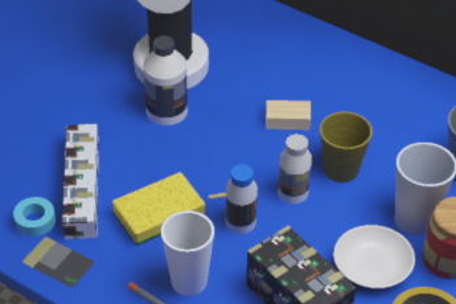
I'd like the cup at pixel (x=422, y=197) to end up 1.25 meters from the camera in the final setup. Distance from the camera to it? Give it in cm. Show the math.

True size ≈ 12.5 cm
Endpoints: (423, 233), (428, 142)
Apparent size = √((428 - 423)² + (233 - 142)²) = 91 px
Focal length ≈ 1100 px
Distance = focal length × true size / apparent size = 1100 × 12.5 / 91 = 151.1 cm
